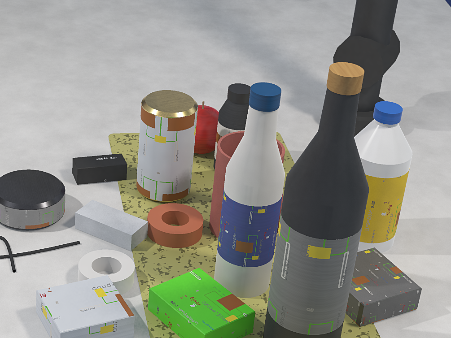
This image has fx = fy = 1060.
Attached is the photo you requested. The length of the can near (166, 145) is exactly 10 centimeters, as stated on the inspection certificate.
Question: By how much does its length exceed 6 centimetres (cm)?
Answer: That comes to 4 centimetres.

